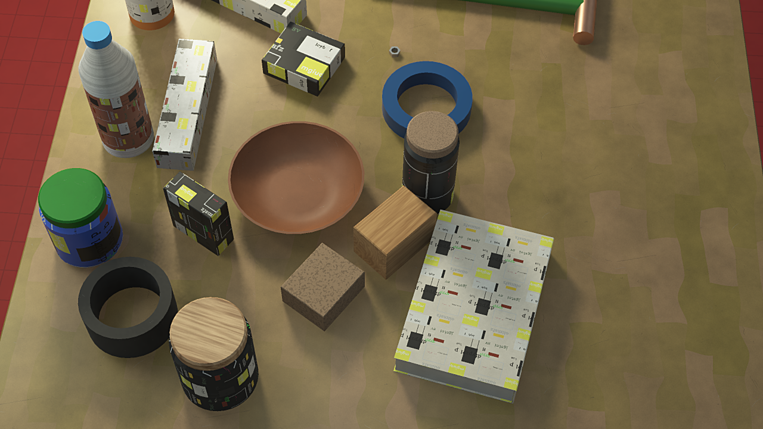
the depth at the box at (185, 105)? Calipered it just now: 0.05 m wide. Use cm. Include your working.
Physical size = 5.0 cm (given)
Endpoints: (164, 100), (206, 109)
Apparent size = sqrt((206 - 164)^2 + (109 - 100)^2) = 43 px
Focal length: about 1150 px
Depth = focal length * physical size / apparent size = 1150 * 5.0 / 43 = 133.7 cm
